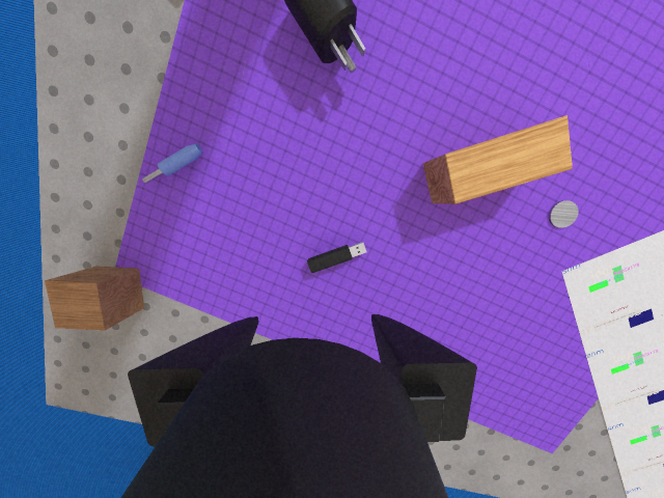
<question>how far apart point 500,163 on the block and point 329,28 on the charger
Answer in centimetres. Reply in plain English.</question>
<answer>Just about 12.2cm.</answer>
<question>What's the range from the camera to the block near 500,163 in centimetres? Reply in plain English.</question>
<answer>The camera is 13.7cm from the block near 500,163.</answer>
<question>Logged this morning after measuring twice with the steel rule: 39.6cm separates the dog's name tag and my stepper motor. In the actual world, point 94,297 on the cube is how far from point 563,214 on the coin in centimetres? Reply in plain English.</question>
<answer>Around 34.2cm.</answer>
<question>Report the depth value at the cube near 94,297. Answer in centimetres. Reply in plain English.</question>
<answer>Maybe 16cm.</answer>
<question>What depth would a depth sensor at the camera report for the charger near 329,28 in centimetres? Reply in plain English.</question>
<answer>Roughly 12.6cm from the viewpoint.</answer>
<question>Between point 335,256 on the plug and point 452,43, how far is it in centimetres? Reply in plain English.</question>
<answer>roughly 16.4cm</answer>
